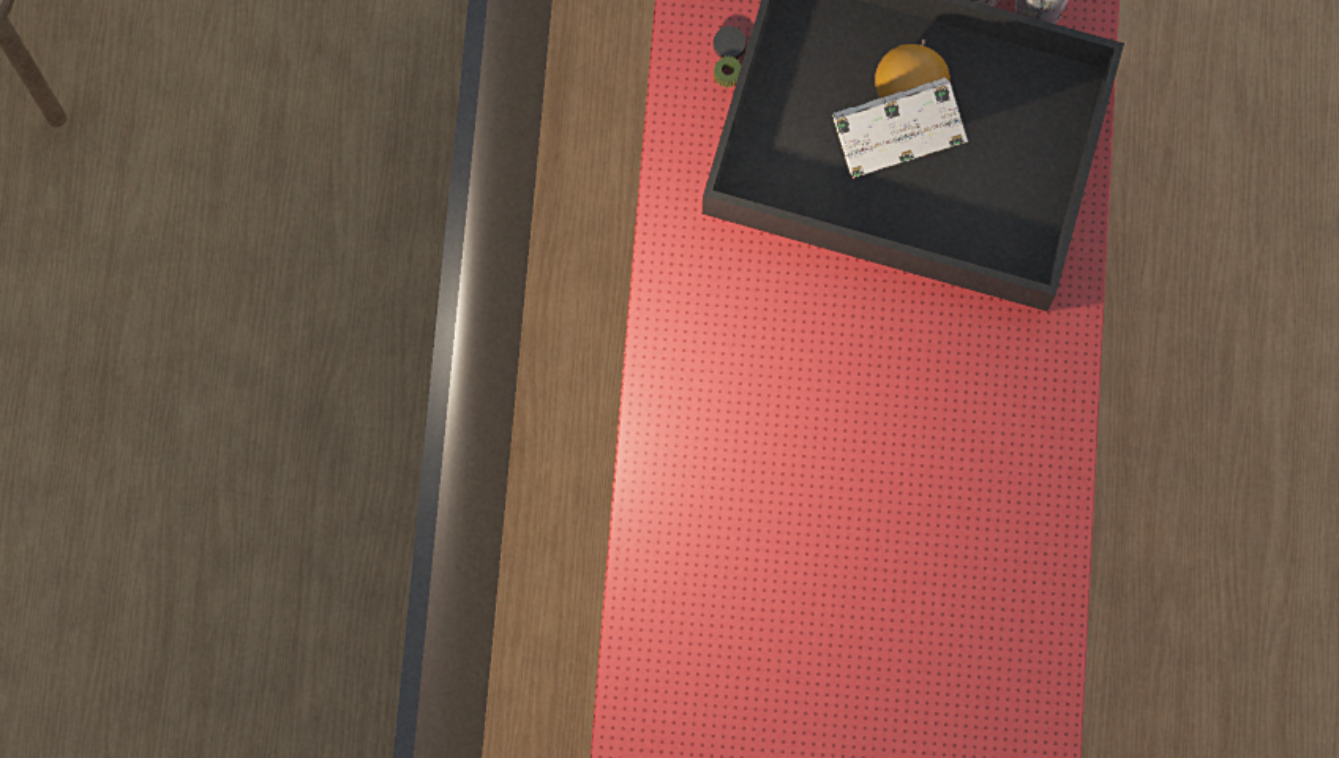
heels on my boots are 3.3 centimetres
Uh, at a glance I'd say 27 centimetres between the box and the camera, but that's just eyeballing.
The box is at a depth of 335 centimetres.
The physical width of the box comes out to 7 centimetres.
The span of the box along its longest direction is 13 centimetres.
